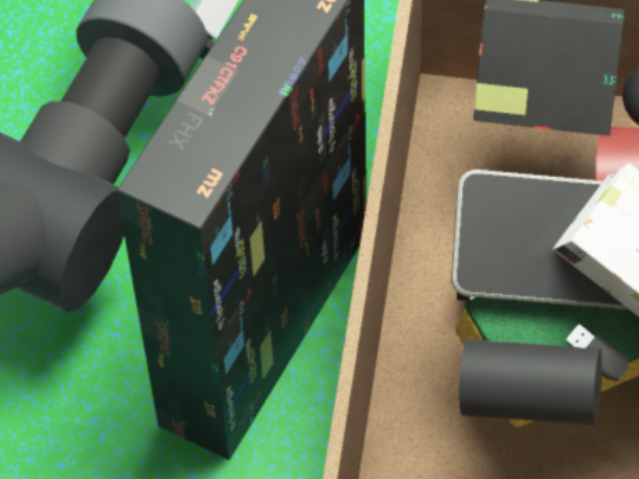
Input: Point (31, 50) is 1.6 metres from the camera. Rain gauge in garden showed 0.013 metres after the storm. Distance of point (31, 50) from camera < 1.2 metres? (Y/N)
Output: N.
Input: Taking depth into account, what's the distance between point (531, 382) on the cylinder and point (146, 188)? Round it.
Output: 0.2 metres.
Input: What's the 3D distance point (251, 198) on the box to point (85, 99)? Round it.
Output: 0.2 metres.
